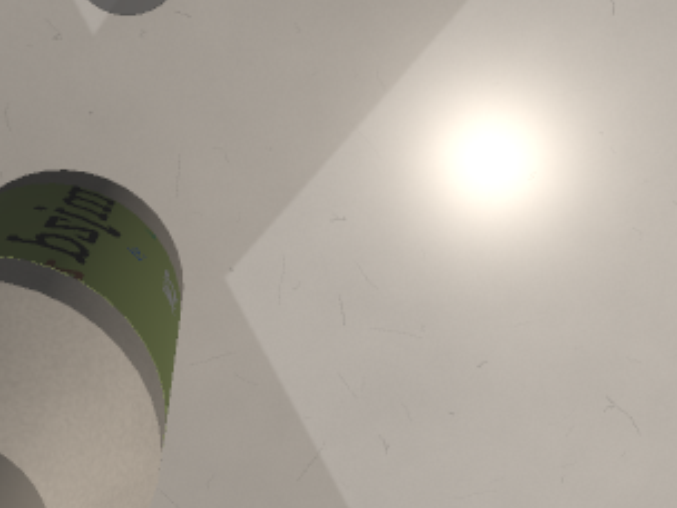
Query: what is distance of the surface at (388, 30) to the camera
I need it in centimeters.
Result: about 20 centimetres
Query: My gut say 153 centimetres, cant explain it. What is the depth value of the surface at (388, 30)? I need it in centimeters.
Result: about 20 centimetres
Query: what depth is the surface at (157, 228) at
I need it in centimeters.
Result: about 20 centimetres
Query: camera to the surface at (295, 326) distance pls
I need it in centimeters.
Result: about 22 centimetres
